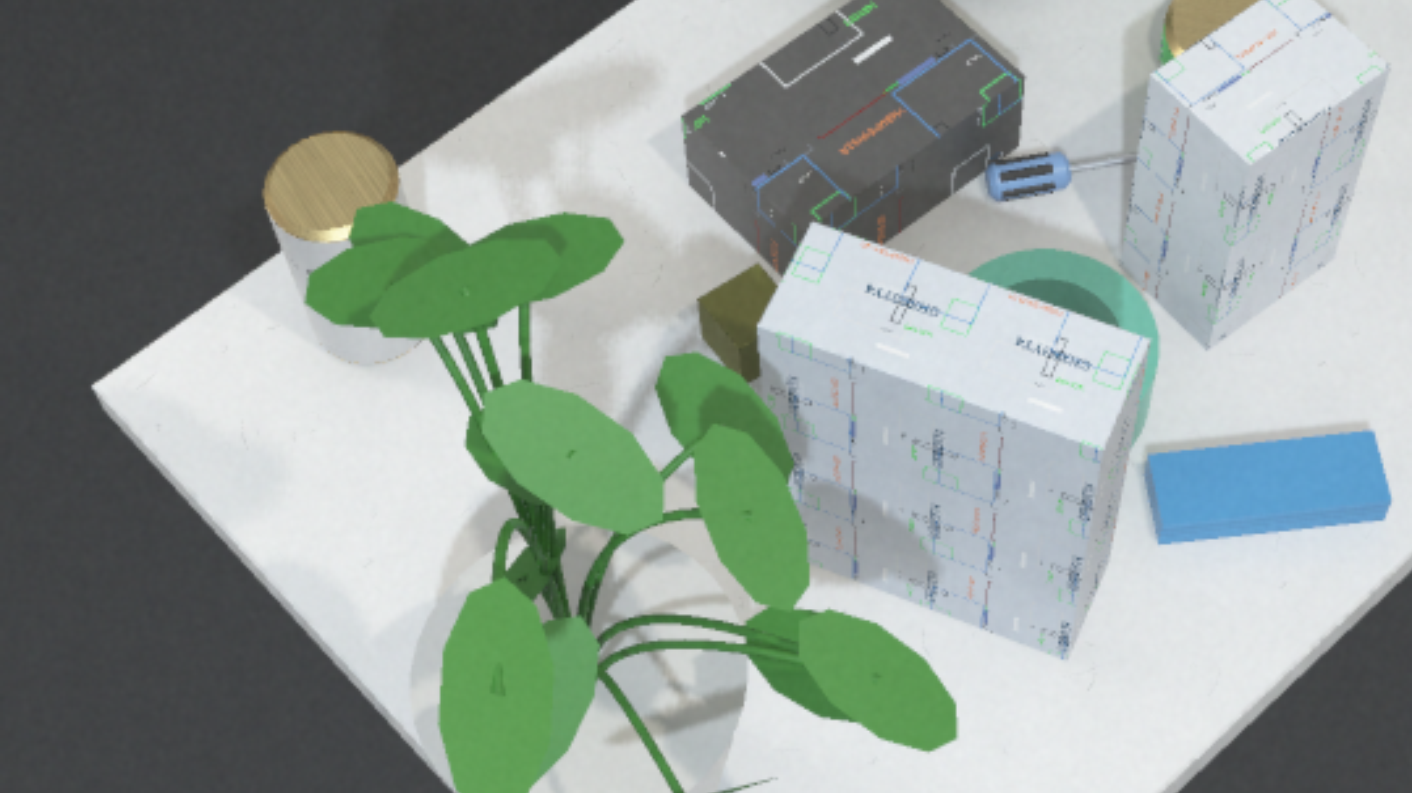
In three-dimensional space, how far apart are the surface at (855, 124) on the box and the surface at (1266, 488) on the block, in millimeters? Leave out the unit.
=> 284
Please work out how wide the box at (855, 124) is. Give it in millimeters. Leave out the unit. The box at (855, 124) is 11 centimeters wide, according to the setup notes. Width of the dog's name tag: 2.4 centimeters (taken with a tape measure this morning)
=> 110
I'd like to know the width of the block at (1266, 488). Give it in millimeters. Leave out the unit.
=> 43
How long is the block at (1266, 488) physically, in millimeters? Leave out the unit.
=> 114
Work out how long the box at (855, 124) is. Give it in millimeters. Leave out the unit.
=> 162
